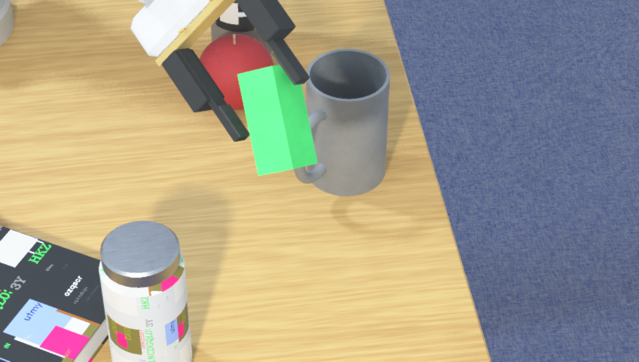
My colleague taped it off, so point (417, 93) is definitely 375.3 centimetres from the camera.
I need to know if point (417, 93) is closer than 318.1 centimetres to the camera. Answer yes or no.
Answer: No
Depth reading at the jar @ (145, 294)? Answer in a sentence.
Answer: It's 141 centimetres away.
